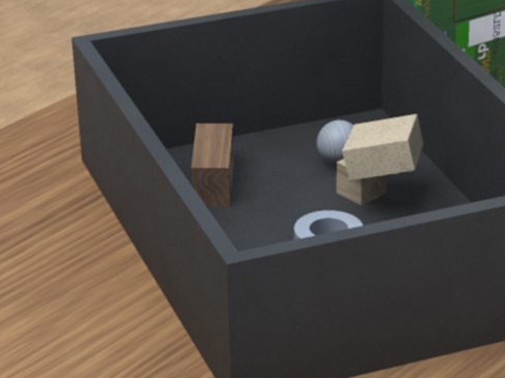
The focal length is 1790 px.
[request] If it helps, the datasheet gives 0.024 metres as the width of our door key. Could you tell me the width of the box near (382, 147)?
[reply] approximately 0.07 metres
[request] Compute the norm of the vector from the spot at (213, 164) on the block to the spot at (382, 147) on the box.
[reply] approximately 0.15 metres
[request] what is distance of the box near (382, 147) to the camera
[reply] approximately 1.47 metres
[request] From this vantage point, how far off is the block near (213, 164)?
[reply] approximately 1.51 metres
